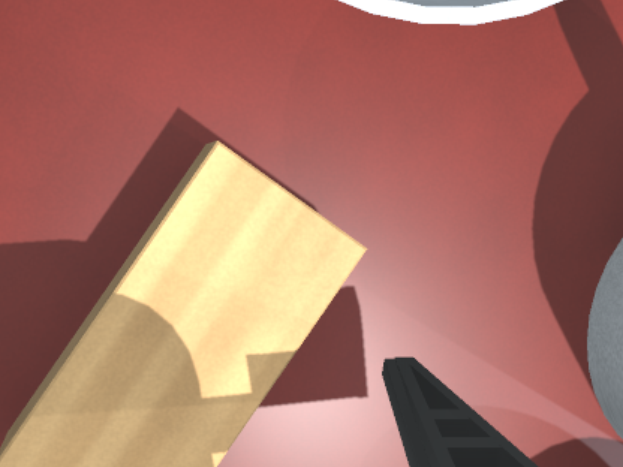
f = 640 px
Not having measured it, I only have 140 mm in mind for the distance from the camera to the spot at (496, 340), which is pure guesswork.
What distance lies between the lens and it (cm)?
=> Seen from the camera, the spot at (496, 340) lies at a depth of 16 cm.
